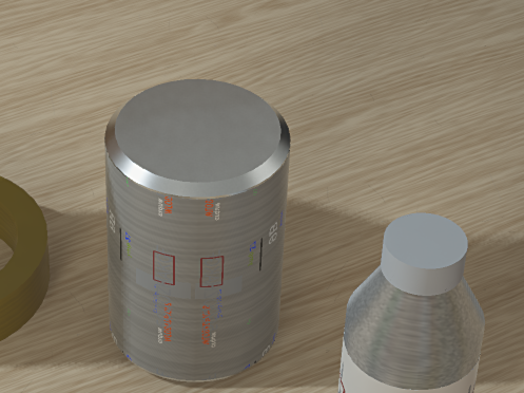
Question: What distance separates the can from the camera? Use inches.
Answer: 27

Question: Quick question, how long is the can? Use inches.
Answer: 5

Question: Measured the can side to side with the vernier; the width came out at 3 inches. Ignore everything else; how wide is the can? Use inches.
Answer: 3

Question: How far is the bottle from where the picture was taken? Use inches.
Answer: 27

